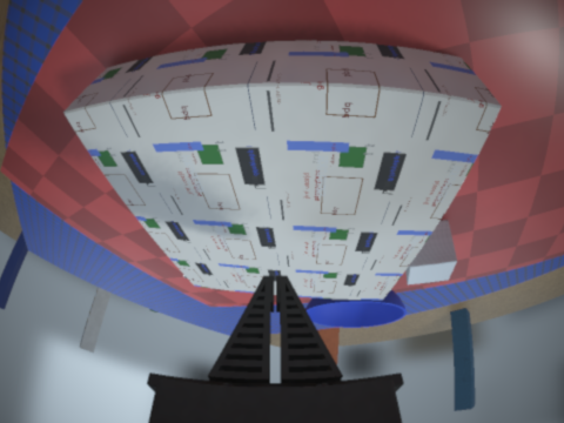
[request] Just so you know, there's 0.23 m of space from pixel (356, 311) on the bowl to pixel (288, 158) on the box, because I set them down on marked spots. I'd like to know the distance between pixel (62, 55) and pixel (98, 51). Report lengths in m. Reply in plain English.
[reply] Straight line: 0.022 m.
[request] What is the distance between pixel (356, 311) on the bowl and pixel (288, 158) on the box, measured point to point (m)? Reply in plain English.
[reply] I get 0.23 m.
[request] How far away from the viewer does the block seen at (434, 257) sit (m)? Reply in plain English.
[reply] It's 0.14 m away.
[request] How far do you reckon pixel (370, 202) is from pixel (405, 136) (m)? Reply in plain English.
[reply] 0.031 m
